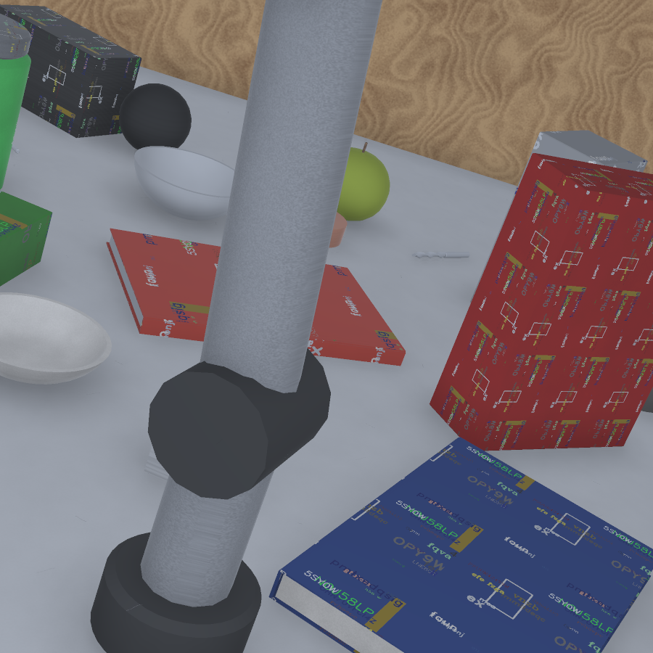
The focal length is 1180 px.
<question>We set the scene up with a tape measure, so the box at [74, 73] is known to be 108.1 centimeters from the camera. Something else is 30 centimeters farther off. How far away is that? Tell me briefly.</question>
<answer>It works out to 138.1 centimeters.</answer>
